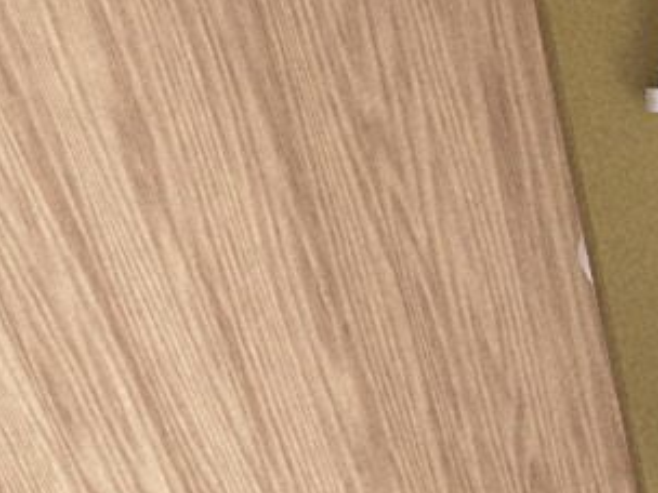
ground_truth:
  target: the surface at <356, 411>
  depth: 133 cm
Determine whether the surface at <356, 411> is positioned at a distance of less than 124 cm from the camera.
no
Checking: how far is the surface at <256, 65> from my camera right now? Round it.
119 cm
